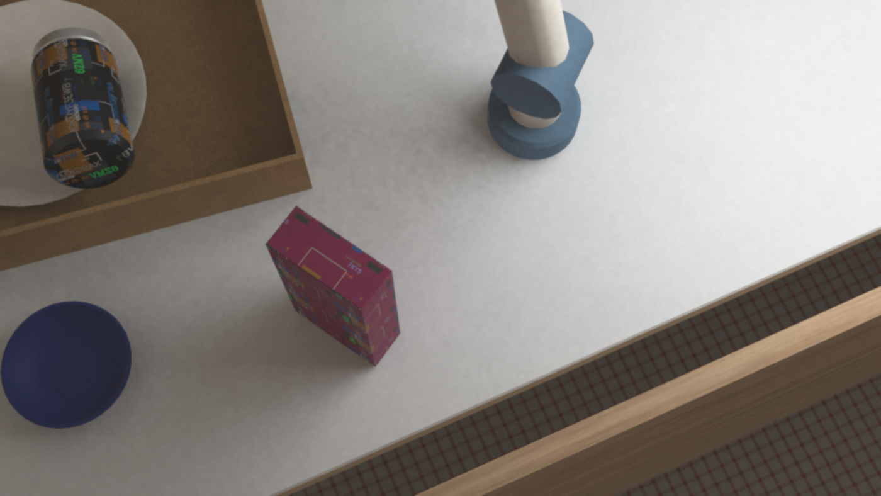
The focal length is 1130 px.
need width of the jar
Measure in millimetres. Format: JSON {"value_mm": 75}
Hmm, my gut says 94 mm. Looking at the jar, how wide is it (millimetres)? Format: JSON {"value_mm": 75}
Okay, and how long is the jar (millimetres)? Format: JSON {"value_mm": 156}
